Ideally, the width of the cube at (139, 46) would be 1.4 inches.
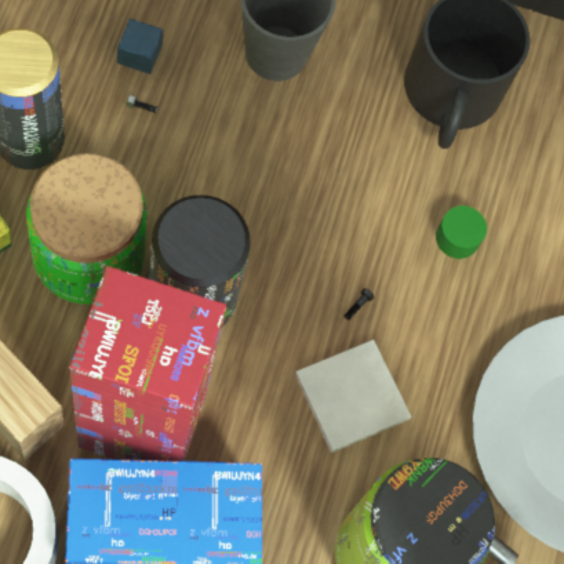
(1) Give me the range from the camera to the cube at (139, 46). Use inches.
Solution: 44.2
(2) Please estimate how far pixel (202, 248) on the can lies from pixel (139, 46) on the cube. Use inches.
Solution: 8.9
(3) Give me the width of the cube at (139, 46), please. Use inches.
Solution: 1.2
